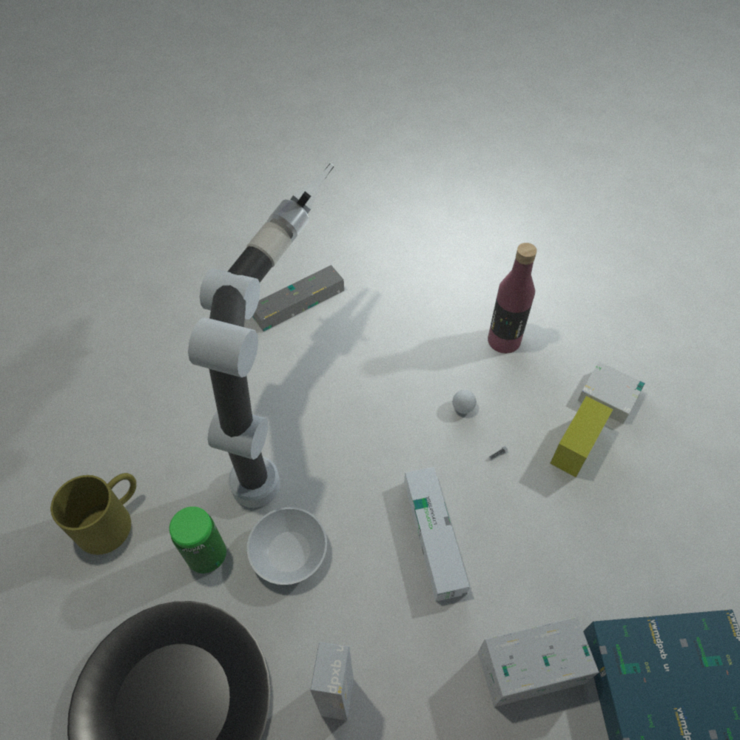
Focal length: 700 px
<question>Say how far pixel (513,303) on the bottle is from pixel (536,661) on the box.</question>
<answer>about 537 millimeters</answer>
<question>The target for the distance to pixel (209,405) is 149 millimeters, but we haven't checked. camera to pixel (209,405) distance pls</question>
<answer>about 1184 millimeters</answer>
